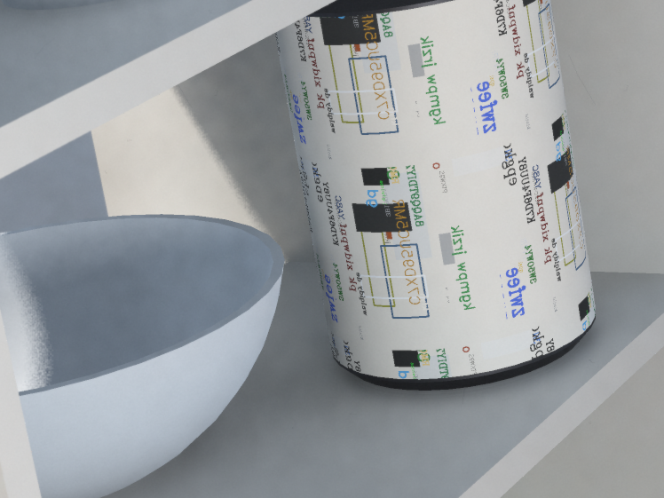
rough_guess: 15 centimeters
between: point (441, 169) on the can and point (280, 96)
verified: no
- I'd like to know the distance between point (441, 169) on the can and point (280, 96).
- 14 centimeters
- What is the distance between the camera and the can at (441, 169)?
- 65.2 centimeters
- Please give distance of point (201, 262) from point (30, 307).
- 5.4 centimeters
